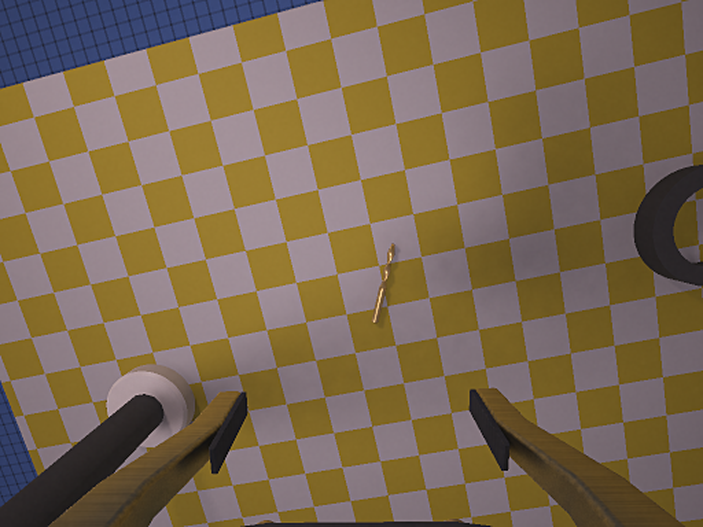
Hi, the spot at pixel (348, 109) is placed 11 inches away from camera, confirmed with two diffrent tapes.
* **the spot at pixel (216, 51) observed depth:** 10.9 inches
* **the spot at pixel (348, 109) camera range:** 11 inches
